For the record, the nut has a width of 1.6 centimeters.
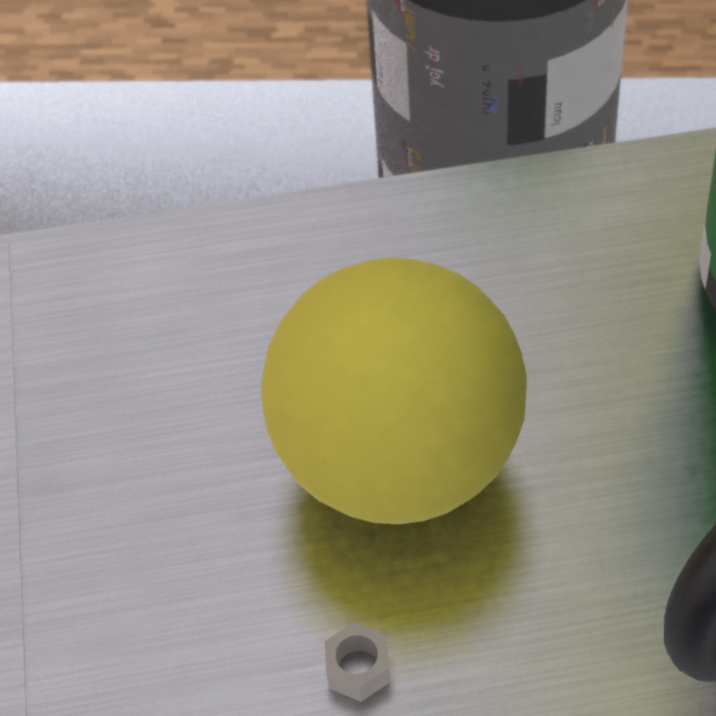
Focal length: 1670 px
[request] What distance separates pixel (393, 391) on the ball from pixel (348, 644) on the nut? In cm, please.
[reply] around 7.2 centimeters
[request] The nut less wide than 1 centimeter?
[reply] no
